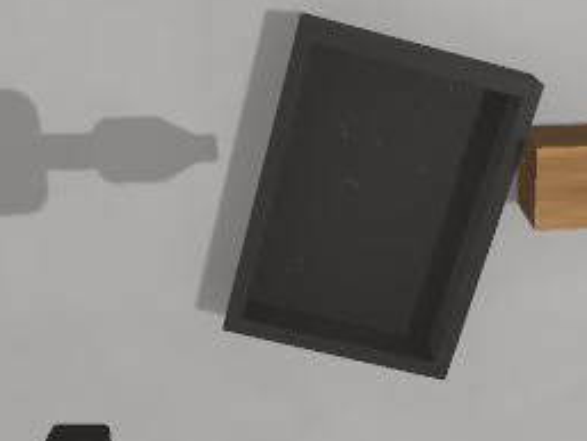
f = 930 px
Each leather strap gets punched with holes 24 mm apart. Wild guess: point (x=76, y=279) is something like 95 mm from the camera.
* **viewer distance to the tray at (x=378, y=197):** 352 mm.
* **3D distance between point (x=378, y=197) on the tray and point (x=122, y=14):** 115 mm.
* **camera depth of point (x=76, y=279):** 371 mm.
